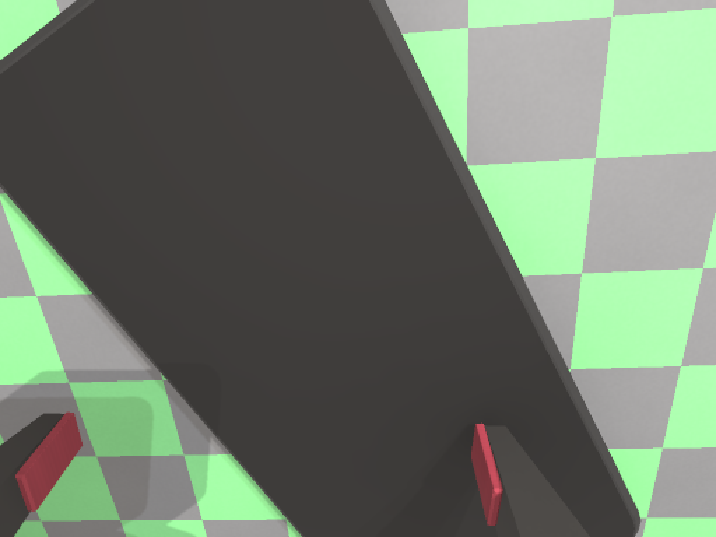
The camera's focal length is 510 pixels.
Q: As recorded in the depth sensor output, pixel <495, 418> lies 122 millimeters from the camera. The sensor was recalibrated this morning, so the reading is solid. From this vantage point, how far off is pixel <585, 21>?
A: 95 millimeters
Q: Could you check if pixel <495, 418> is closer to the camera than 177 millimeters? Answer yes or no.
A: yes
